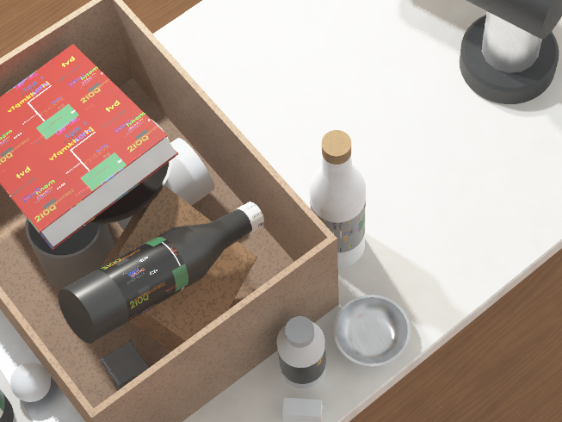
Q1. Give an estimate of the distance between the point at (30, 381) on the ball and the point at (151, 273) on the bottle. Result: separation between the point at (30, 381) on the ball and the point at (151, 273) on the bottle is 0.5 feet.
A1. 0.5 feet

